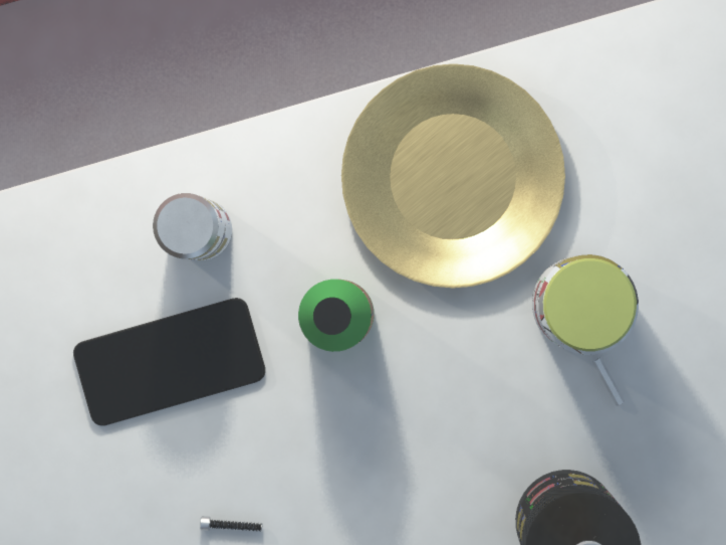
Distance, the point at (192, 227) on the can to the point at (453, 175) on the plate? about 0.8 feet
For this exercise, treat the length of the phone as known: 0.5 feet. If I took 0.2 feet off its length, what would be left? 0.3 feet
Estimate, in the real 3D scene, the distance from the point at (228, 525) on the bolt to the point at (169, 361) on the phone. about 0.5 feet
